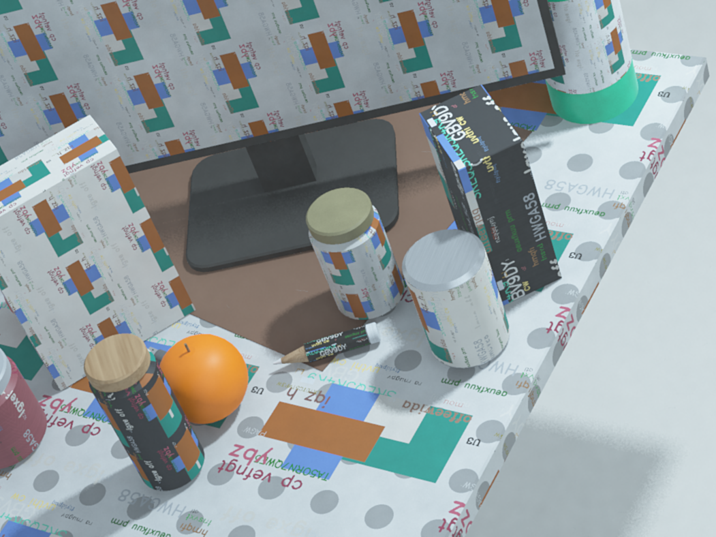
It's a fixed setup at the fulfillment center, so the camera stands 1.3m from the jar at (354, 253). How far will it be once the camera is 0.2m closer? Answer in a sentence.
That would be 1.1m.
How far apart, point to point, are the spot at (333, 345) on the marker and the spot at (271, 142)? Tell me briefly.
Straight line: 0.2m.
